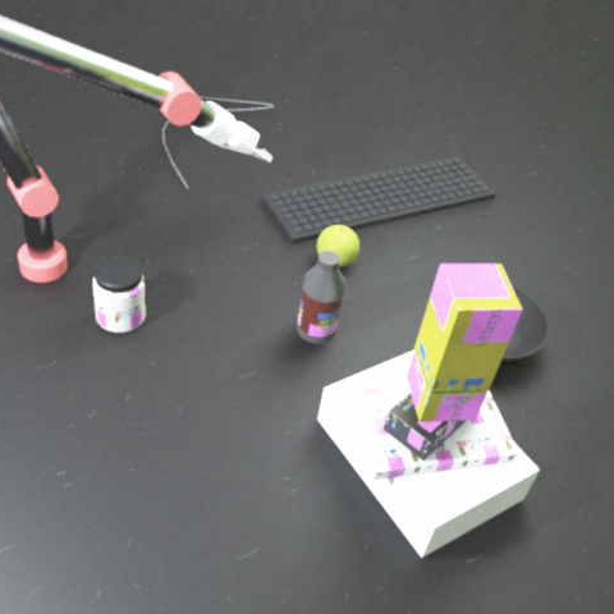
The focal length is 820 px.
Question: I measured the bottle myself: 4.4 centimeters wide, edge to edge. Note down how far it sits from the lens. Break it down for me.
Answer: Actual span: about 4.4 cm, as given
Edges: (301, 292), (340, 300)
Span in pixels = sqrt((340 - 301)^2 + (300 - 292)^2) = 40 px
Depth = focal length * actual span / span in pixels = 820 * 4.4 / 40 = 90.2 cm
